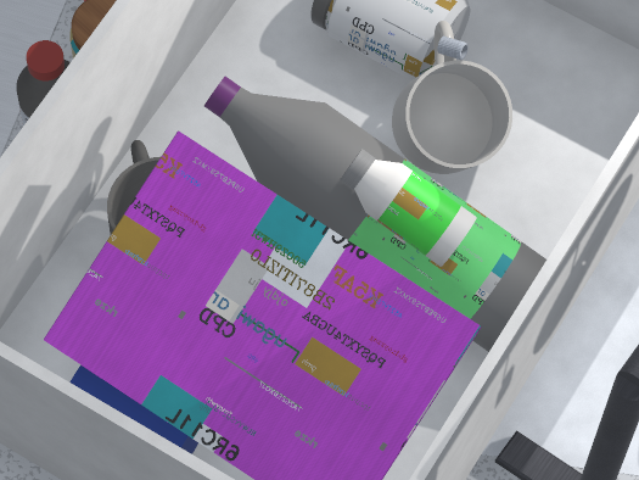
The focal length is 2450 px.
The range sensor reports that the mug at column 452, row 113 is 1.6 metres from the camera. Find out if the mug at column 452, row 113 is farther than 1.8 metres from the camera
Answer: No.
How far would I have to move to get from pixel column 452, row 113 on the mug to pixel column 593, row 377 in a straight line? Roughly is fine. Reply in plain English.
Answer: 0.2 metres
